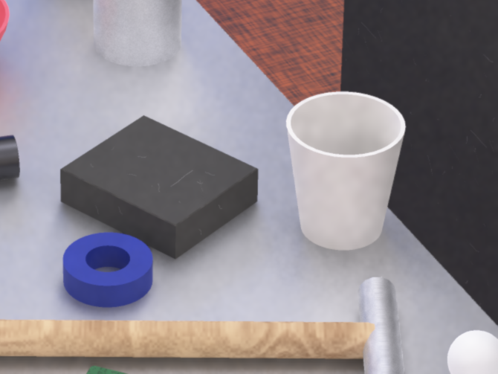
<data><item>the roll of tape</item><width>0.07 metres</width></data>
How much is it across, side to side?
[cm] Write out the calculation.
True size ~ 7.0 cm (given)
Answer: 7.0 cm
